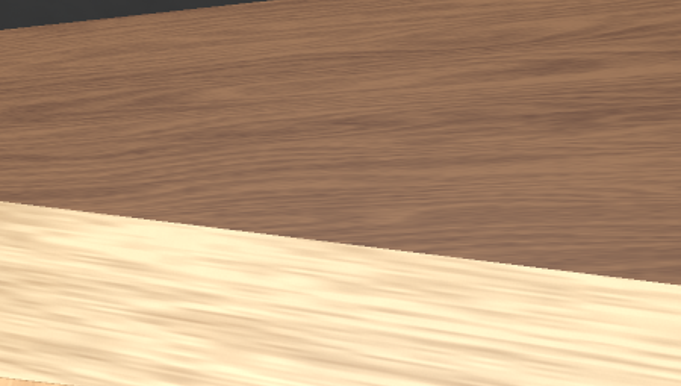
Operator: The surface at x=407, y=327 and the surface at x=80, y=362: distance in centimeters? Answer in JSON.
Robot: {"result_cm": 14}
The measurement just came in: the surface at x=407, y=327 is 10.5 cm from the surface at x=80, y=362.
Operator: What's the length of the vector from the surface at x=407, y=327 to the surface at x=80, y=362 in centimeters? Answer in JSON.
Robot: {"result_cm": 10.5}
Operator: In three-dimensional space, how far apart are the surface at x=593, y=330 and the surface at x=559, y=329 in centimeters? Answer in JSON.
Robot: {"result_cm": 0.9}
